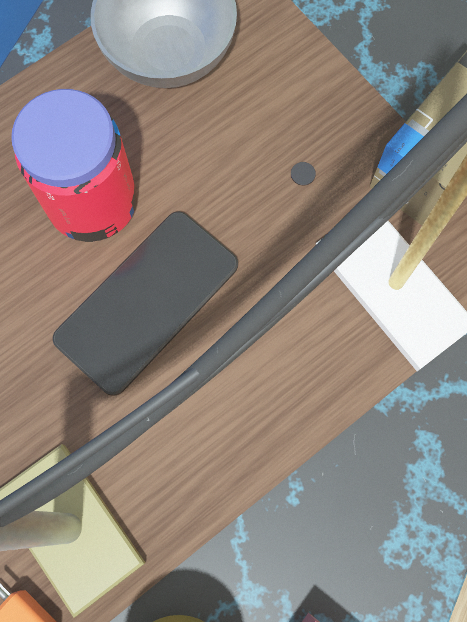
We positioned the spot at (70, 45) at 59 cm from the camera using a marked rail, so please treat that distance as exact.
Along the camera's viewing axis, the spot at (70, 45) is 59 cm out.
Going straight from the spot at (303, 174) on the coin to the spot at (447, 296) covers 13.5 cm.
